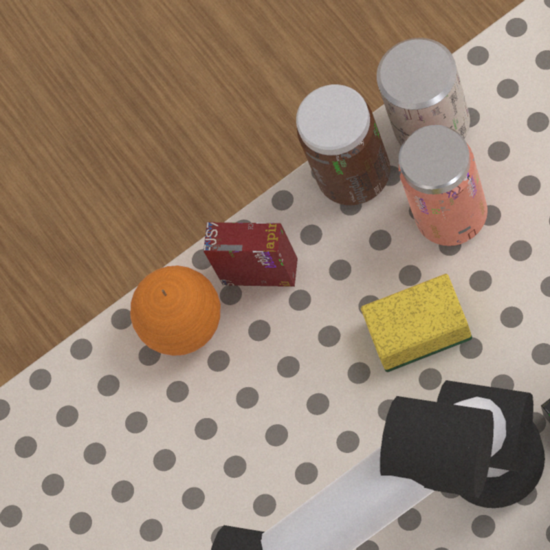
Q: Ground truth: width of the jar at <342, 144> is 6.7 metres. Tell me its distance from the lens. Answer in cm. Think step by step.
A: 6.7 metres can't be right, so I'll go by the picture.
True span: about 7.0 cm
Endpoints: (306, 157), (378, 132)
Span in the image = sqrt((378 - 306)^2 + (157 - 132)^2) = 76 px
Focal length: about 2300 px
Depth = focal length * true span / span in the image = 2300 * 7.0 / 76 = 211.8 cm
